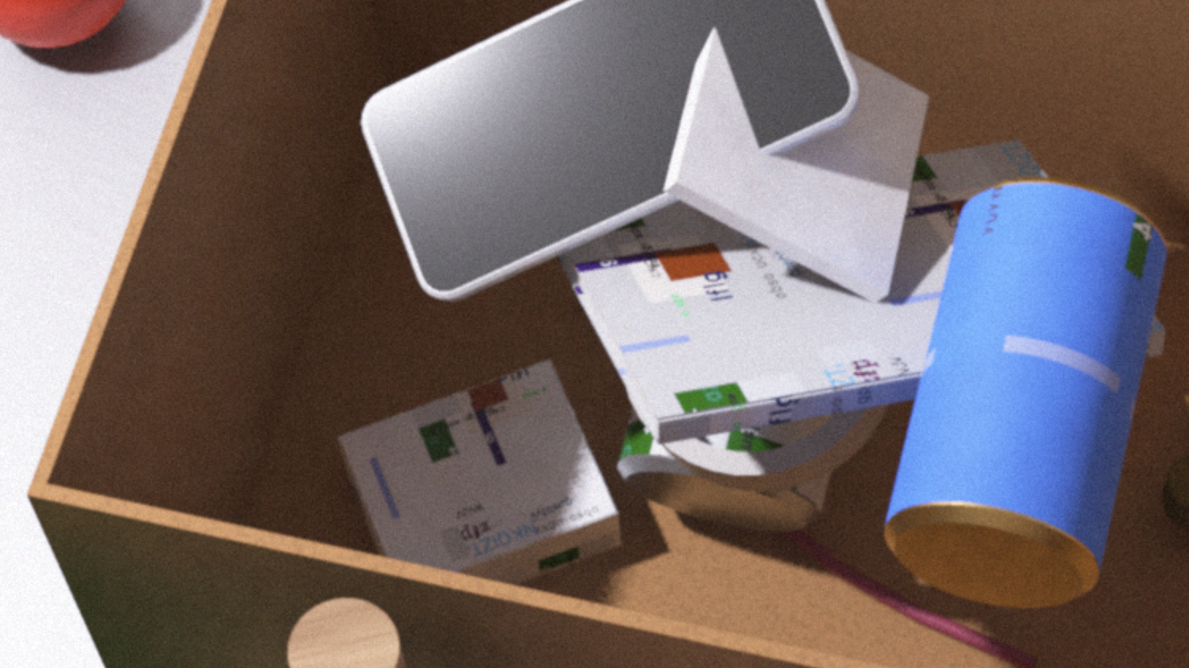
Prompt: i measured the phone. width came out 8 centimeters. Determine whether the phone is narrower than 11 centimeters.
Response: yes

